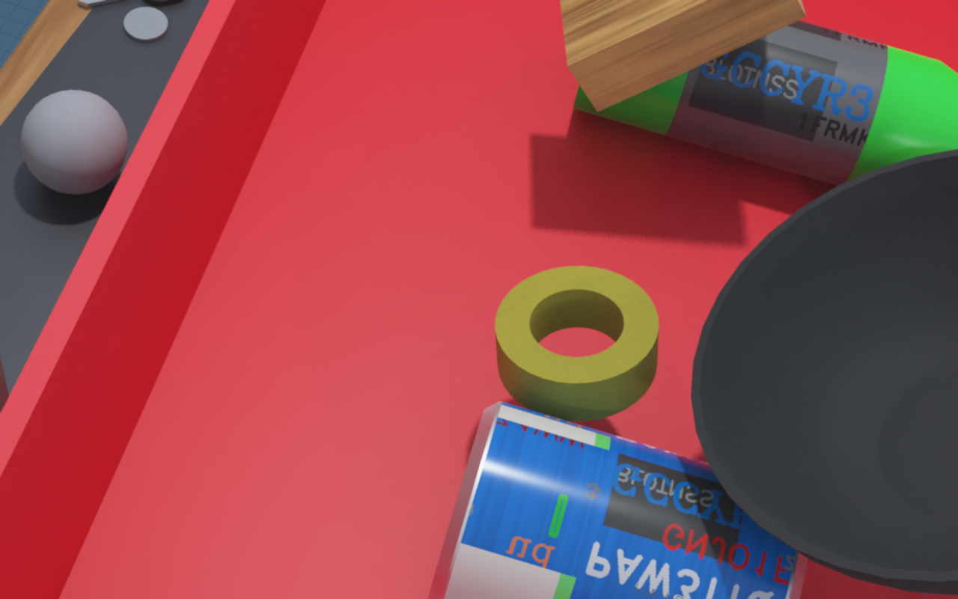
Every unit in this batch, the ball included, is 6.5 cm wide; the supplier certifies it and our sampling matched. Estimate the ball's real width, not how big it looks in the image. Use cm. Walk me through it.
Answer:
Physical size ≈ 6.5 cm, as given
So the width is 6.5 cm.
